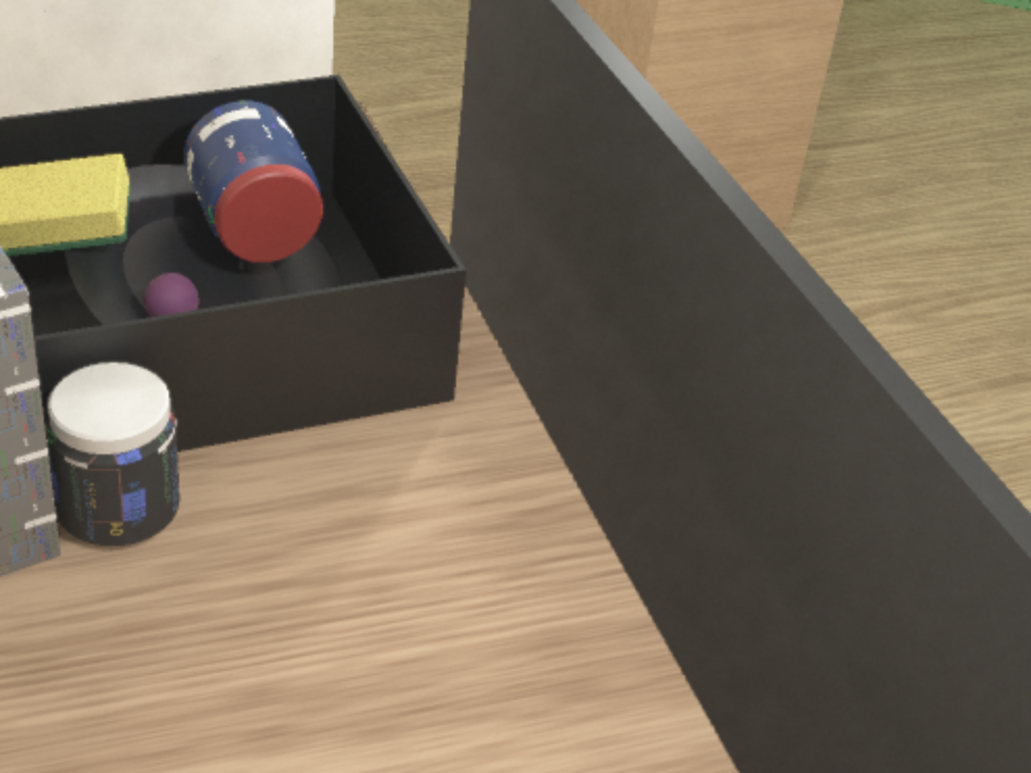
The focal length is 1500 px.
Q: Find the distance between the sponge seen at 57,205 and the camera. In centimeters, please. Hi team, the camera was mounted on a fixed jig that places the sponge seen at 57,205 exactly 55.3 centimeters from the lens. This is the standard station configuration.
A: 55.3 centimeters
